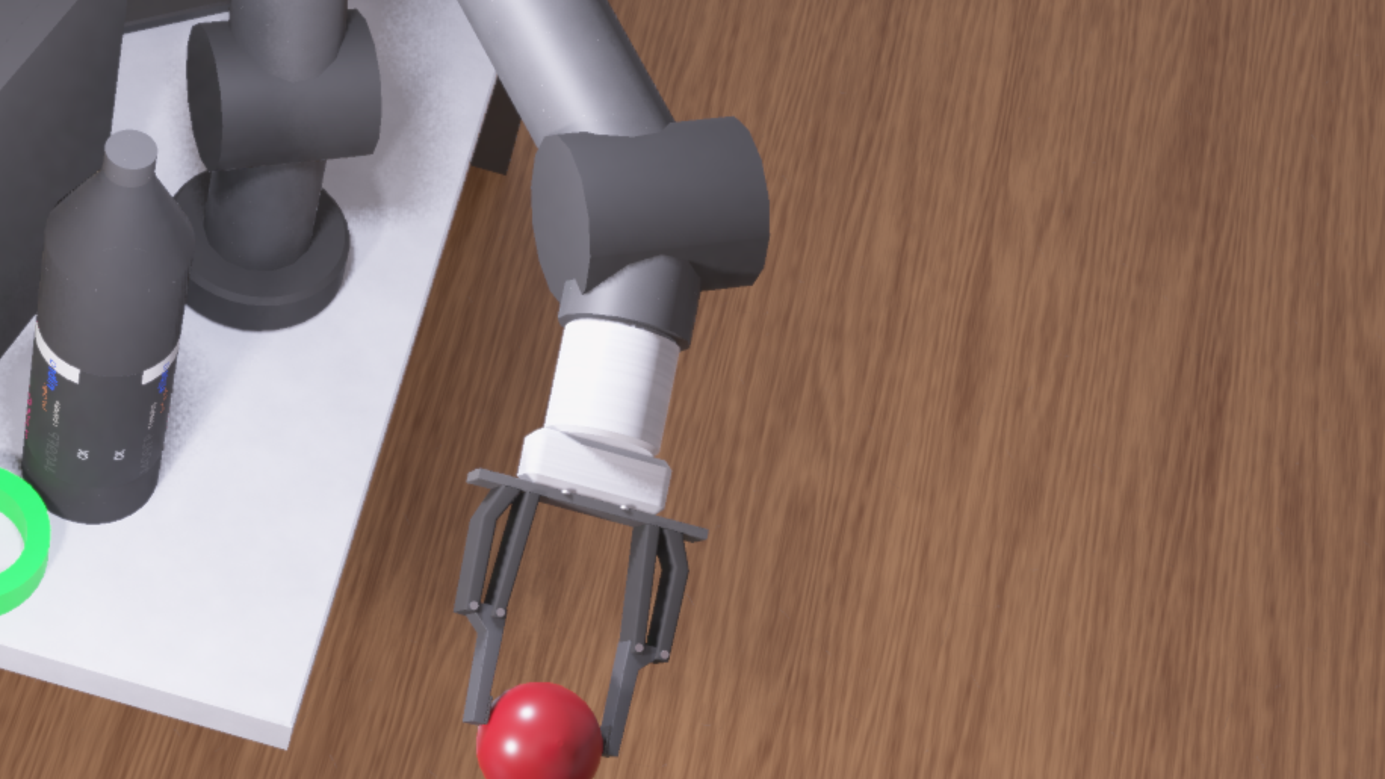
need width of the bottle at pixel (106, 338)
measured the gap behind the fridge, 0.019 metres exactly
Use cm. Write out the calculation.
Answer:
Depth ≈ 198.7 cm
Opposite edges: (36, 316), (178, 337)
Size in pixels = √((178 - 36)² + (337 - 316)²) = 144 px
Focal length ≈ 3340 px
True size = depth × size in pixels / focal length = 198.7 × 144 / 3340 = 8.6 cm
